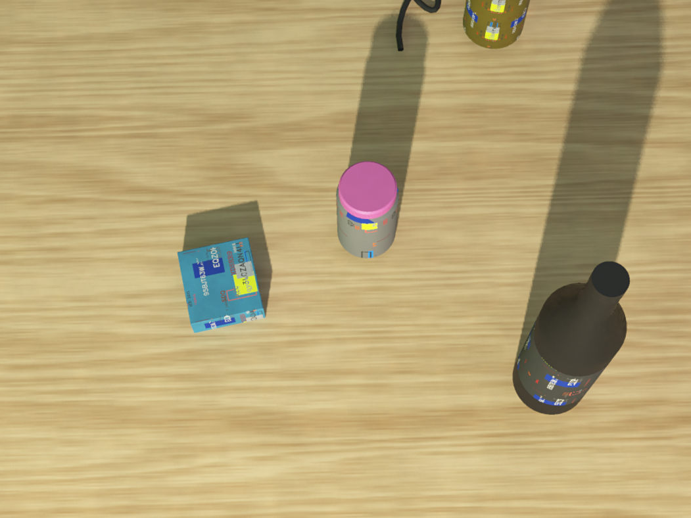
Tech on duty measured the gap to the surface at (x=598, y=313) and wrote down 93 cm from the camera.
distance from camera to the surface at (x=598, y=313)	93 cm
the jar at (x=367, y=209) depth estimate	112 cm
